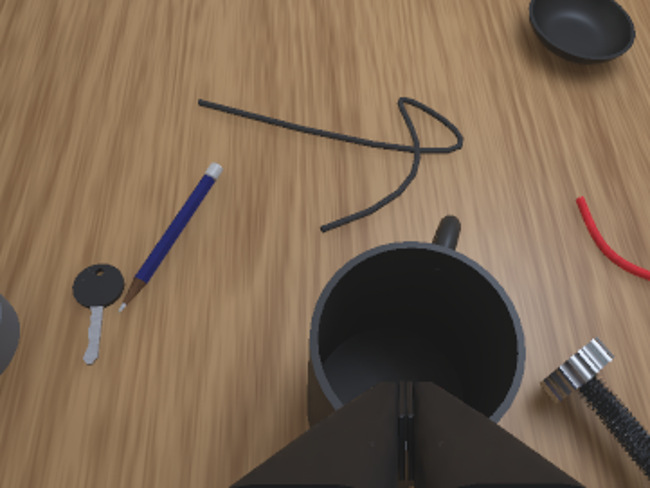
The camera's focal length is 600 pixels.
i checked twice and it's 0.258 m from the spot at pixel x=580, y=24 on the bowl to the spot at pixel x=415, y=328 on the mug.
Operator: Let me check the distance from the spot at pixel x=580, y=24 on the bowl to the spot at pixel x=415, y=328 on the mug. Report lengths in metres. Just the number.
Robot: 0.258
